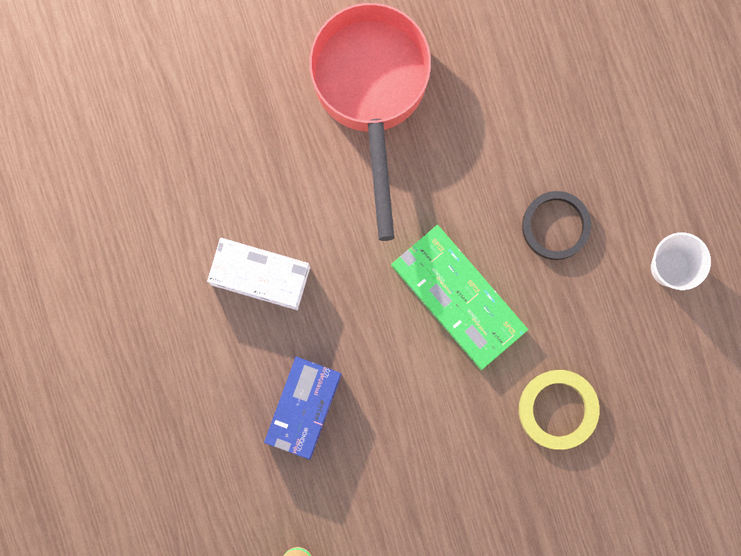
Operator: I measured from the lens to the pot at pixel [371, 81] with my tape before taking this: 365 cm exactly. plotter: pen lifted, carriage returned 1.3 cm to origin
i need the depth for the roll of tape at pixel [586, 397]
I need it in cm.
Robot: 358 cm.
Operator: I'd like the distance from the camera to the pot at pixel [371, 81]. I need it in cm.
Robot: 365 cm.
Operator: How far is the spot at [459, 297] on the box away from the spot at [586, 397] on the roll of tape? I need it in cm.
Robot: 30 cm.
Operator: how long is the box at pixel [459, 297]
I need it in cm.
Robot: 26 cm.
